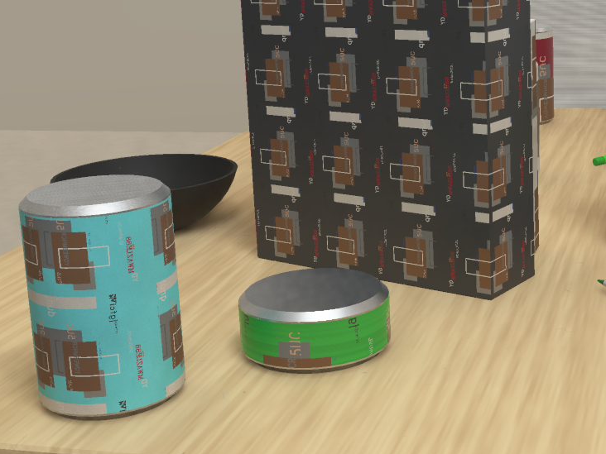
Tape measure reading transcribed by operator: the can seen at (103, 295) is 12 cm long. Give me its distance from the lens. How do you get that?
True span ≈ 12.0 cm (given)
Opposite edges: (92, 176), (114, 418)
Span in pixels = sqrt((114 - 92)^2 + (418 - 176)^2) = 243 px
Focal length ≈ 1150 px
Depth = focal length * true span / span in pixels = 1150 * 12.0 / 243 = 56.8 cm
